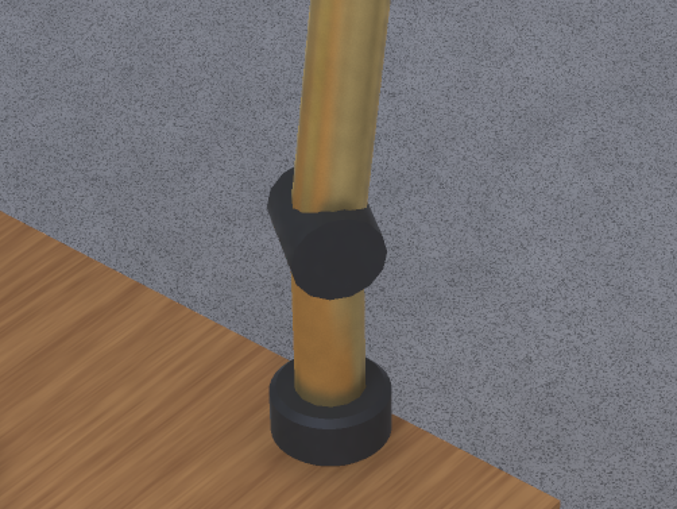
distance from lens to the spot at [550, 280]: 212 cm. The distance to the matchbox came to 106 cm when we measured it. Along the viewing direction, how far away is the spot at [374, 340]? 206 cm
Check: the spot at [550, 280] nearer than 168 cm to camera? No
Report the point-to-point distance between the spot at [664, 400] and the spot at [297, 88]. 50 cm
